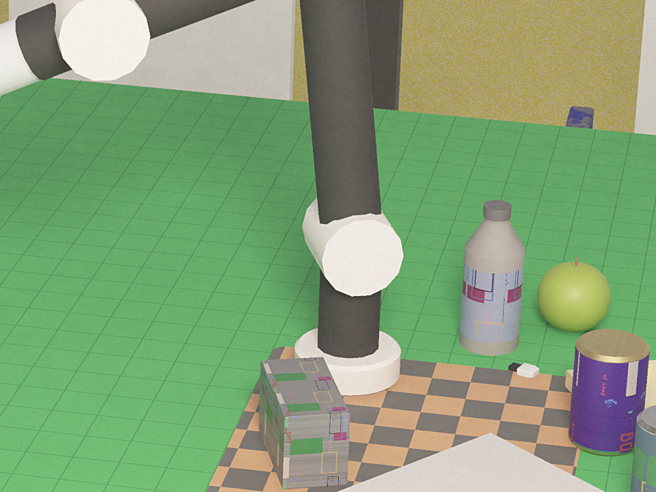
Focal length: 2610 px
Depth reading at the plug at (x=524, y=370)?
9.1 ft
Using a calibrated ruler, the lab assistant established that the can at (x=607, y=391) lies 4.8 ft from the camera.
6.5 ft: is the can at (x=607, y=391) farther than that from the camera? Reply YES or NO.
NO
